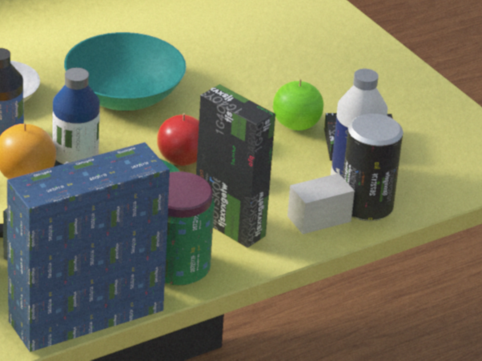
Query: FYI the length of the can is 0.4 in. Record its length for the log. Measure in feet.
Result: I think there's been a mix-up: it looks like 0.4 feet, not 0.4 in.
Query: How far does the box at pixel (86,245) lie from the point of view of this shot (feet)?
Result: 7 feet
